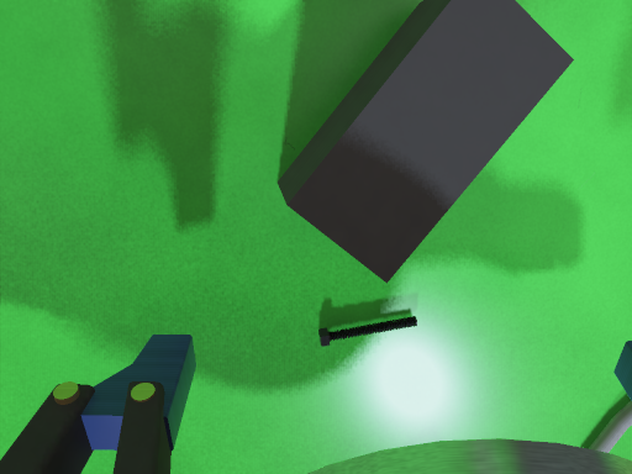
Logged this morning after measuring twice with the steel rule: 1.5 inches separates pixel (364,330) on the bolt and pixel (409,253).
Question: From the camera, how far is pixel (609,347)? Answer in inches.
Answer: That's 5.5 inches.

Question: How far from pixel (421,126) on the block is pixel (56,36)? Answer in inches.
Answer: It comes to 2.9 inches.

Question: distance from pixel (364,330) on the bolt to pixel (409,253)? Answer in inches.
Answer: Using the given value, 1.5 inches.

